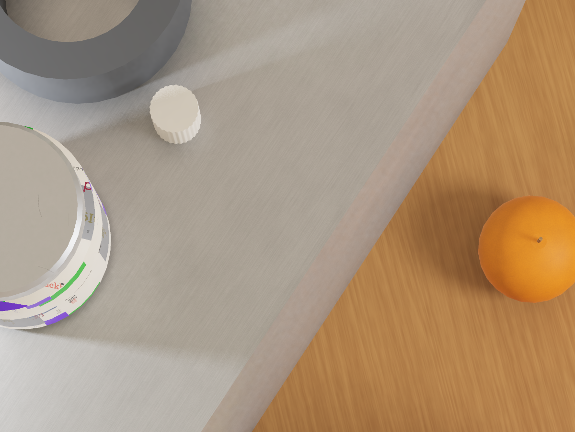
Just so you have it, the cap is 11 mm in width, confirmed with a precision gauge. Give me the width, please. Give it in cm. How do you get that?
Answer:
Physical span = 1.1 cm, as given
So the width is 1.1 cm.
